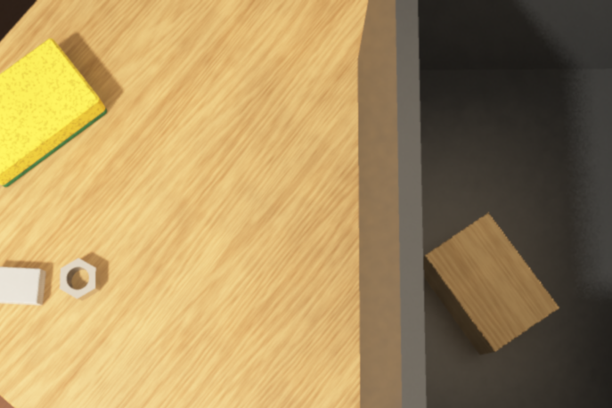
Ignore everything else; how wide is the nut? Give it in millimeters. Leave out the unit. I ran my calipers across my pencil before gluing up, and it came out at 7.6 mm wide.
32
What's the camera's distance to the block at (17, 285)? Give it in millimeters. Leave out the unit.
548
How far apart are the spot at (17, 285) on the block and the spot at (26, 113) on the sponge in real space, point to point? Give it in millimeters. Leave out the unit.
126
